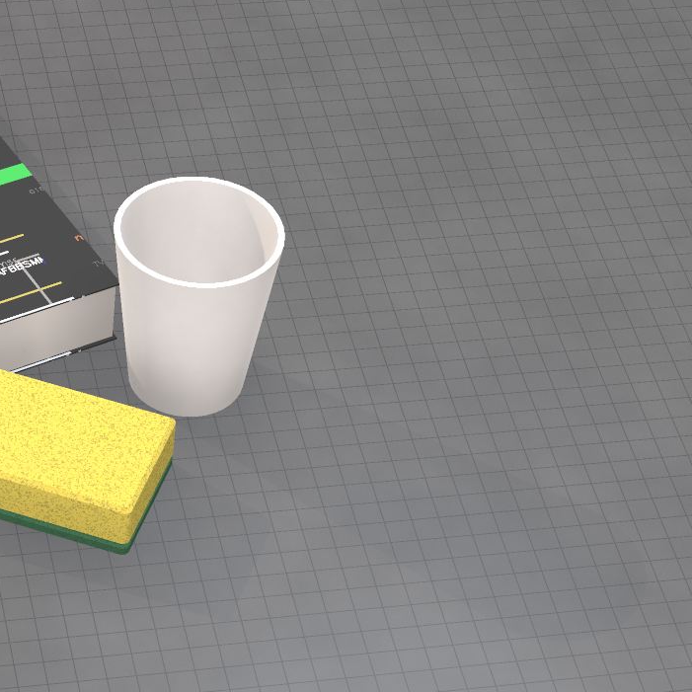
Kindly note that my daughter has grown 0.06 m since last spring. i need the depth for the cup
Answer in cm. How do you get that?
Actual size ≈ 11.0 cm
Edge pixels: (193, 176), (217, 411)
Size in pixels = √((217 - 193)² + (411 - 176)²) = 236 px
Focal length ≈ 3070 px
Distance from the camera = focal length · actual size / size in pixels = 3070 · 11.0 / 236 = 143.1 cm
